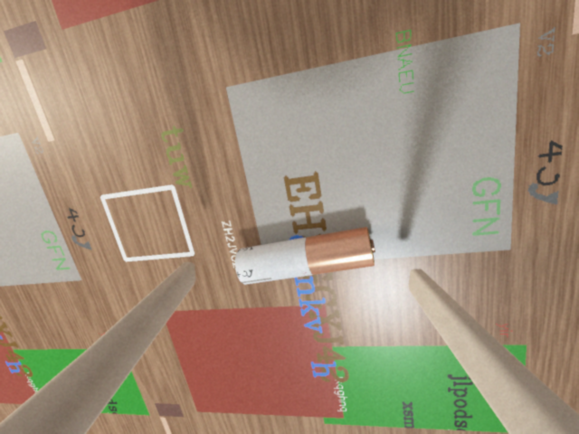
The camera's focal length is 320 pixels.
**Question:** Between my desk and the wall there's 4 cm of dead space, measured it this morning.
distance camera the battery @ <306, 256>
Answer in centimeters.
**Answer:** about 14.4 cm

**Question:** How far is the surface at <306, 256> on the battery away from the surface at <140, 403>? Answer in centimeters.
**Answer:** about 18.6 cm

